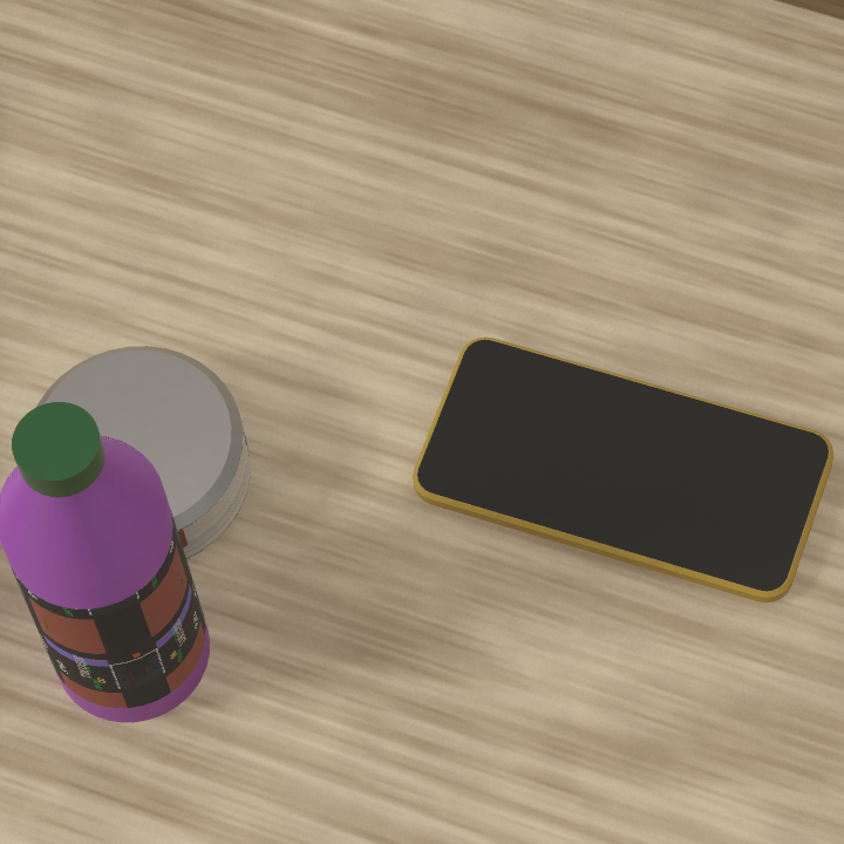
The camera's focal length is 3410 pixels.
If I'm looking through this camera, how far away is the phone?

1341 millimeters

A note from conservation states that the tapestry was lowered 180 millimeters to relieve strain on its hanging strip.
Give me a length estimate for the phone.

155 millimeters

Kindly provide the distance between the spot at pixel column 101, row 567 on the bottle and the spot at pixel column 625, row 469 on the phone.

241 millimeters

